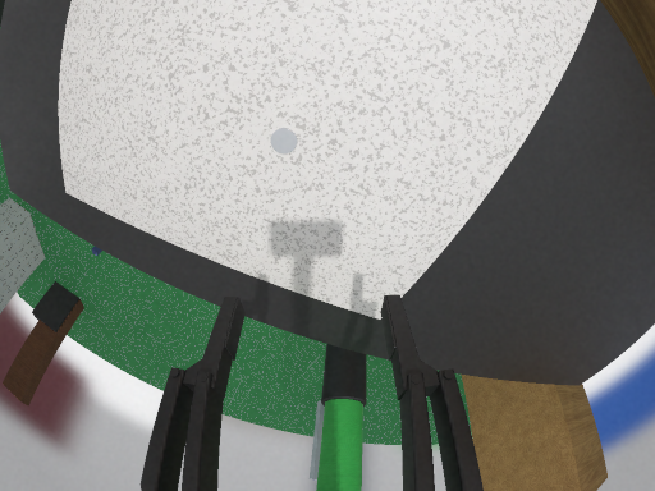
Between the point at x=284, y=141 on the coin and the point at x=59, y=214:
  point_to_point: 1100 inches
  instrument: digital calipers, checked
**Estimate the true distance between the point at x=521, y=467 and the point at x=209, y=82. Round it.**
around 54 inches

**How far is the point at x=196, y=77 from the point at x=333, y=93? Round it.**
around 4 inches

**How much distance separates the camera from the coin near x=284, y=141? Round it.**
around 7 inches

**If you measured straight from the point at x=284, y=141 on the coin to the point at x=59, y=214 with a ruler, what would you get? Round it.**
1100 inches can't be right. It looks like about 15 inches.

